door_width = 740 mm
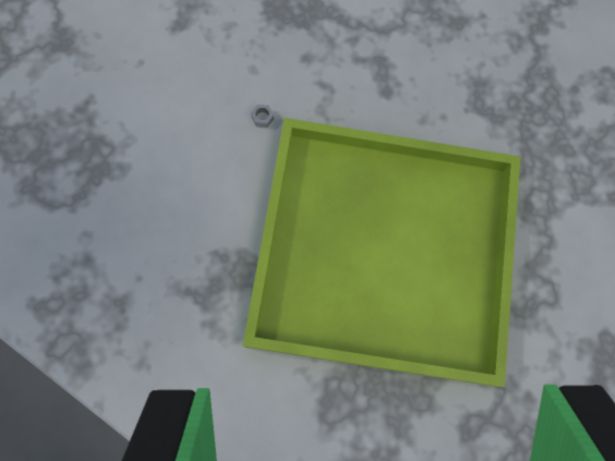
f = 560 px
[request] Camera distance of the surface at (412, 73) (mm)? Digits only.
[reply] 383
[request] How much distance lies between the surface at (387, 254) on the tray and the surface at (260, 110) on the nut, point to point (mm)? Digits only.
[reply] 125
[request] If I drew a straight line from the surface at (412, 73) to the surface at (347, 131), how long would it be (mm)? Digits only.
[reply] 71
